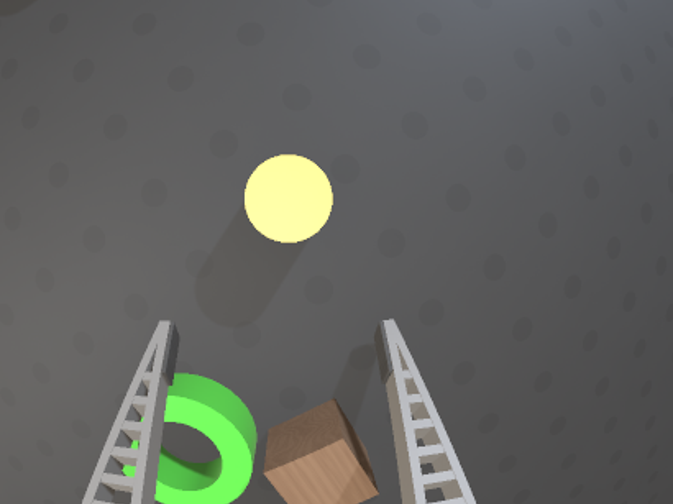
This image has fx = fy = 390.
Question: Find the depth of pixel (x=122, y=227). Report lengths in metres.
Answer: 0.125 m

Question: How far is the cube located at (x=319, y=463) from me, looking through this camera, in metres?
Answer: 0.112 m

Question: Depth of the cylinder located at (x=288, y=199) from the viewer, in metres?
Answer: 0.11 m

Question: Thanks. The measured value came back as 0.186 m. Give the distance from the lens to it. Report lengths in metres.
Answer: 0.186 m

